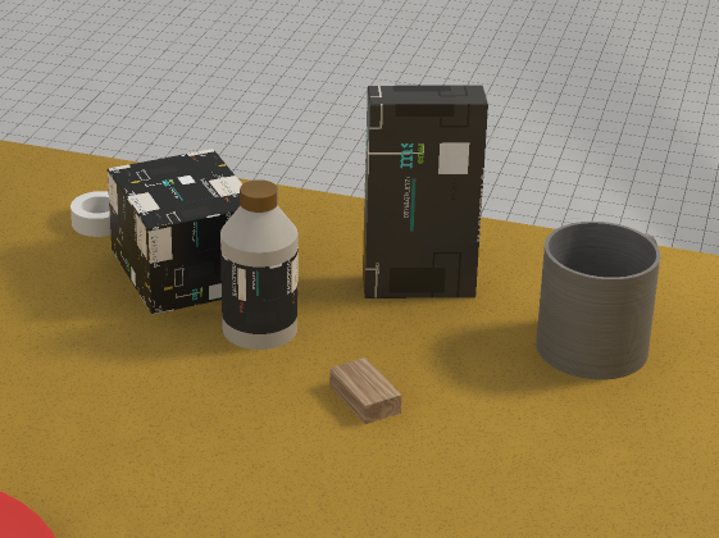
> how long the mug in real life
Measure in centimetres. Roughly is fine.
I'd put the mug at 13 centimetres.
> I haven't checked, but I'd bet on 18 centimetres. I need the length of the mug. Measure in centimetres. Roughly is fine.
Somewhere around 13 centimetres.
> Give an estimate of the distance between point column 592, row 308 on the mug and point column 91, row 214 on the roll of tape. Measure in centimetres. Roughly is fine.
About 47 centimetres apart.
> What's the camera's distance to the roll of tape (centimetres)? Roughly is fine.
Somewhere near 147 centimetres.
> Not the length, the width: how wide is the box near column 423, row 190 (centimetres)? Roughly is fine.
Just about 10 centimetres.
